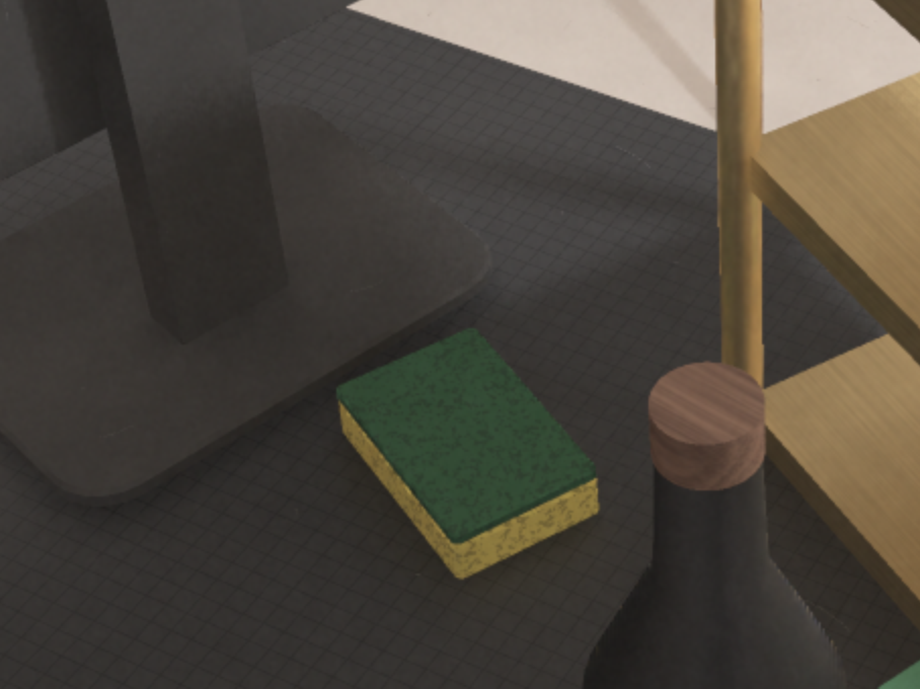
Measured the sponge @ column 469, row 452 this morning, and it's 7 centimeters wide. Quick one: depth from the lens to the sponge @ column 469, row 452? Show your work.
Actual span: about 7.0 cm (as stated)
Edges: (400, 502), (534, 397)
Span in pixels = sqrt((534 - 400)^2 + (502 - 397)^2) = 170 px
Focal length: about 2520 px
Depth = focal length * actual span / span in pixels = 2520 * 7.0 / 170 = 103.8 cm
